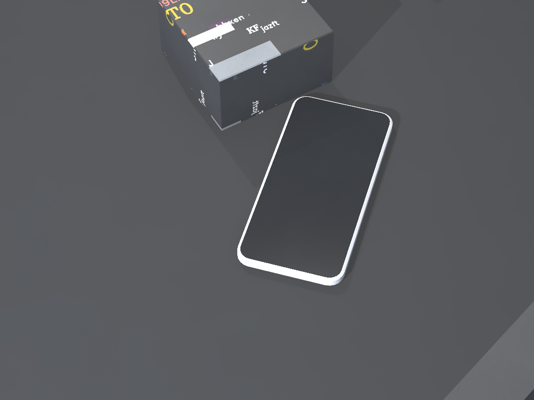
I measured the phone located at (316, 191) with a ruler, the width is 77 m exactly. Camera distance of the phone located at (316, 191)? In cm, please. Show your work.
77 m can't be right, so I'll go by the picture.
Physical size ≈ 7.7 cm
Opposite edges: (266, 173), (366, 206)
Apparent size = √((366 - 266)² + (206 - 173)²) = 105 px
Focal length ≈ 1520 px
Distance = focal length × physical size / apparent size = 1520 × 7.7 / 105 = 111.5 cm
